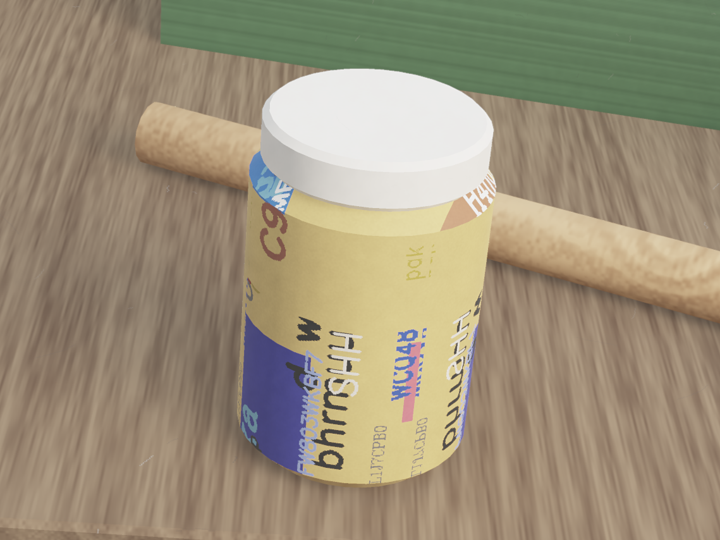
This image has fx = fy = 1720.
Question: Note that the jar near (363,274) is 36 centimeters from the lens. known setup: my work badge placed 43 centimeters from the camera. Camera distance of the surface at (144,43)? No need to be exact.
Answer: It's 61 centimeters away.

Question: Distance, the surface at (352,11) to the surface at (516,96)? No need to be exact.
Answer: I get 6 centimeters.

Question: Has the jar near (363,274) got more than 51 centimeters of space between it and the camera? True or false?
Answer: False.

